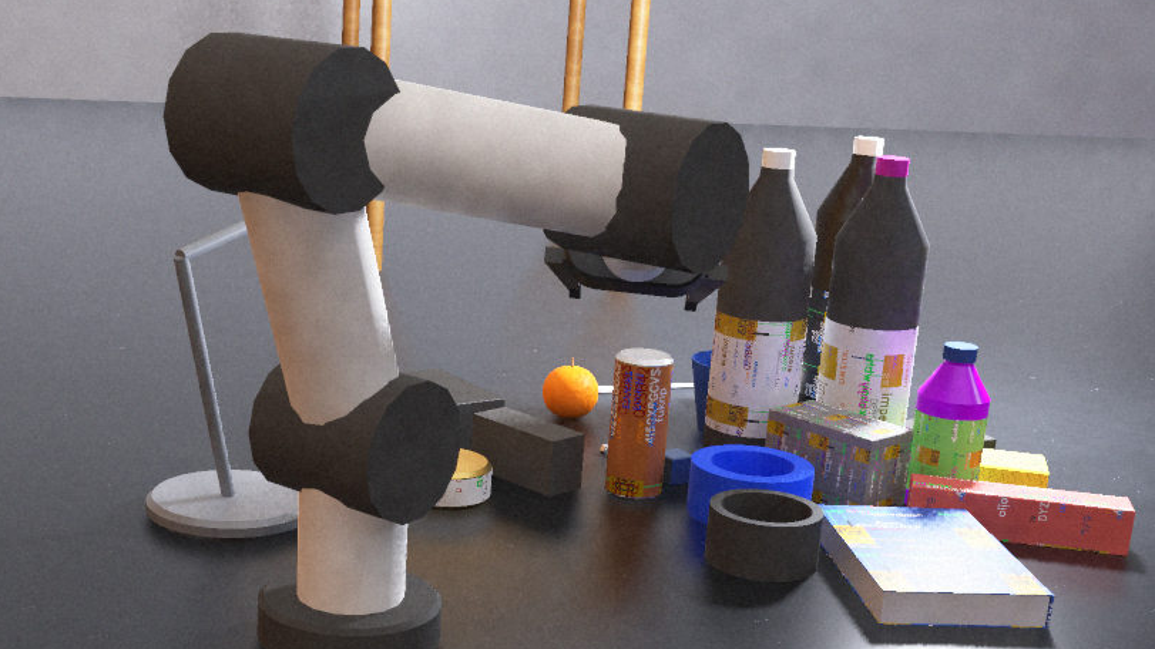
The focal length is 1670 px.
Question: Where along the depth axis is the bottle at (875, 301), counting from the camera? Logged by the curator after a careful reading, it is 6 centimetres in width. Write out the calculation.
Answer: Physical span: about 6.0 cm (given)
Endpoints: (830, 281), (922, 294)
Apparent span = sqrt((922 - 830)^2 + (294 - 281)^2) = 93 px
Distance from the camera = focal length * physical span / apparent span = 1670 * 6.0 / 93 = 107.7 cm
